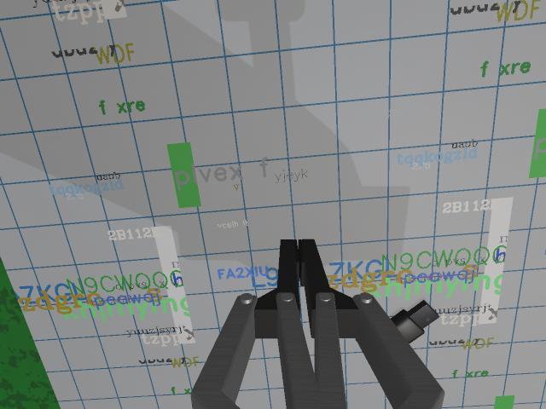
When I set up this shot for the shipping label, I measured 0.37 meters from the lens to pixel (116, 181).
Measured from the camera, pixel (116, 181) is 0.37 meters away.
